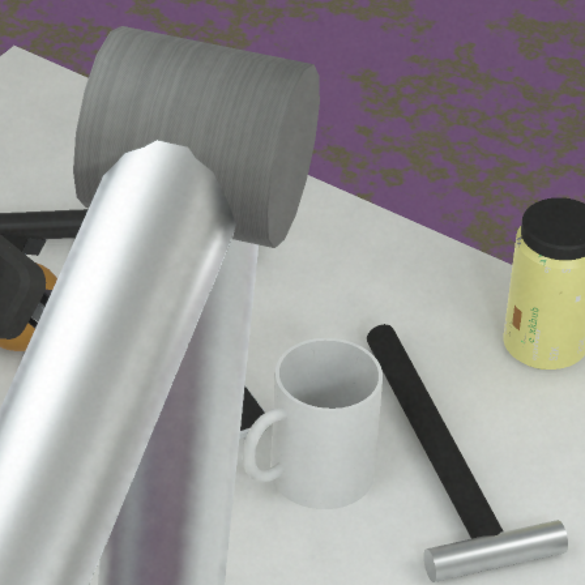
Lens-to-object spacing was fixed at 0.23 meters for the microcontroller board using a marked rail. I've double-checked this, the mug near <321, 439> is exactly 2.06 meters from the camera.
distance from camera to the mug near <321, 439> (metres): 2.06
